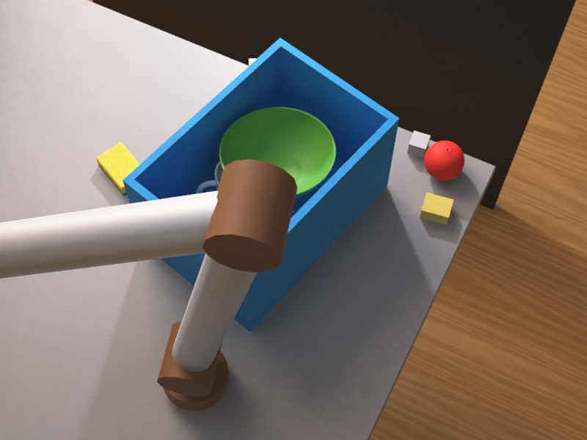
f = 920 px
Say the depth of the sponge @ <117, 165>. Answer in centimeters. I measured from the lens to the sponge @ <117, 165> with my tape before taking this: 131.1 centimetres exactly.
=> 131.1 centimetres.
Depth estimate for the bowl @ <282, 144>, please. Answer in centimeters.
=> 125.5 centimetres.
